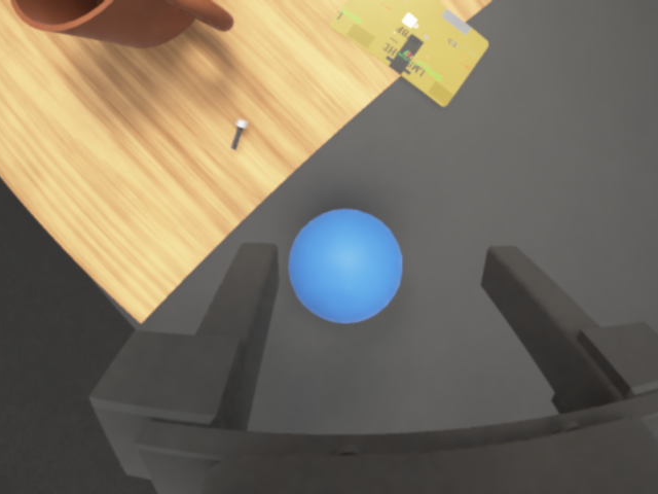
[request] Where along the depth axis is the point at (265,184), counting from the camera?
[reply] Roughly 0.237 meters
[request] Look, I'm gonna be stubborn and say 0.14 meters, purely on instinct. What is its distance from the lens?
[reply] Roughly 0.237 meters
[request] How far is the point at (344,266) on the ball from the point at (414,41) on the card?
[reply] Roughly 0.14 meters
